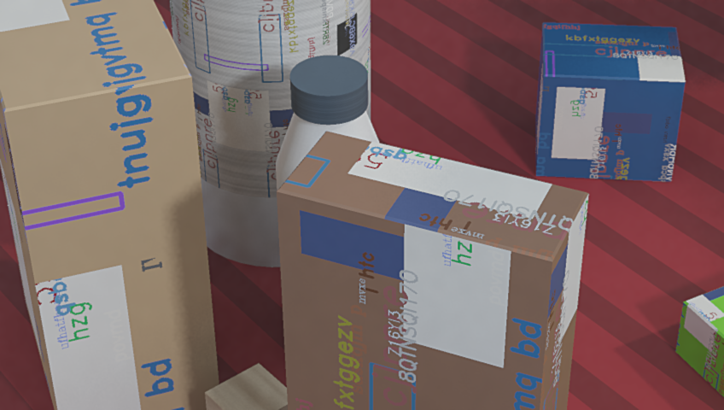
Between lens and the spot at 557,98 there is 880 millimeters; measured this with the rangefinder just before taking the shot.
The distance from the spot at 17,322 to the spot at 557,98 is 336 millimeters.
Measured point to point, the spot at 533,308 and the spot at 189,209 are 194 millimeters apart.
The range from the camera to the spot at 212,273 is 842 millimeters.
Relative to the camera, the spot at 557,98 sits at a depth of 880 millimeters.
